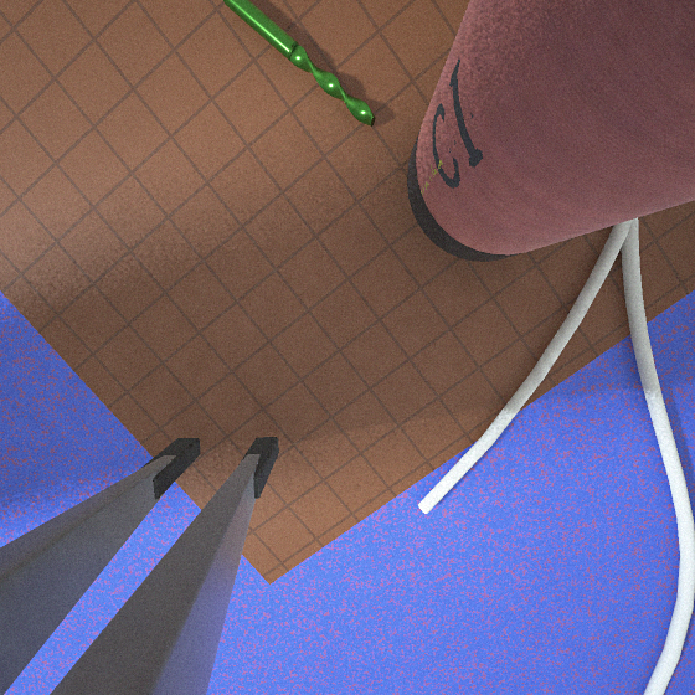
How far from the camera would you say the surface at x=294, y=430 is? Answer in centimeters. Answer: 11.6 centimetres
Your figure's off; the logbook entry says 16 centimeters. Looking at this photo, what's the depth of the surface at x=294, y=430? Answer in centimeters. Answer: 16 centimetres
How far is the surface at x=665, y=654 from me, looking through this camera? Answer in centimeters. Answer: 17.3 centimetres
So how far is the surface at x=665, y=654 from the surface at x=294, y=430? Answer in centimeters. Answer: 25.8 centimetres
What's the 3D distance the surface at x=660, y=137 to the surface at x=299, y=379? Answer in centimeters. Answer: 14.2 centimetres
